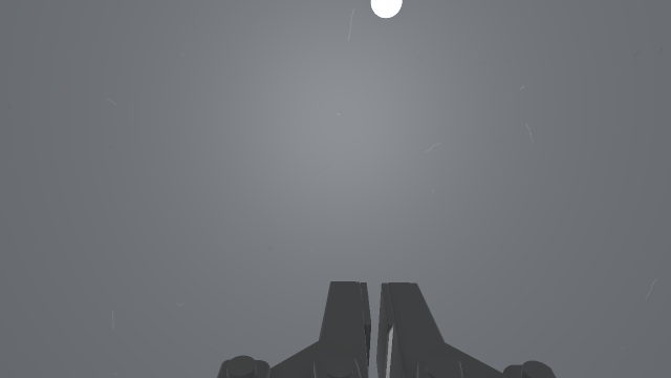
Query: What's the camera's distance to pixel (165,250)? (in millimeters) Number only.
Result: 409
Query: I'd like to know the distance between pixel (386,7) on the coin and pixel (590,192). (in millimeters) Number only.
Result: 206
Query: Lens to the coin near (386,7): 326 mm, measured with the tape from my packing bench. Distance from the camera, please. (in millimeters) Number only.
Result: 326
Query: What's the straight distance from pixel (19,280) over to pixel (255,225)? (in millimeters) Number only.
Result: 213
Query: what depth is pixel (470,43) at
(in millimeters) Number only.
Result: 335
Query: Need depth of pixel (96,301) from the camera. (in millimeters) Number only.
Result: 432
